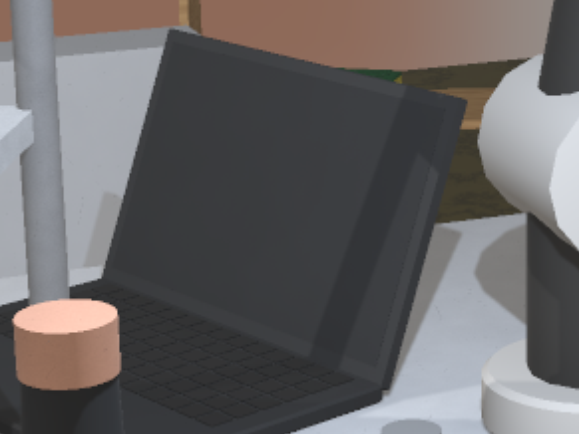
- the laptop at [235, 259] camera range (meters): 1.53
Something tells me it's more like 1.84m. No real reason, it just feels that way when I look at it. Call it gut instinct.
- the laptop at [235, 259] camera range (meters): 1.53
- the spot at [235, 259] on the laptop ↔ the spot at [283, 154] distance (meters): 0.08
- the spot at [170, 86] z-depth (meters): 1.61
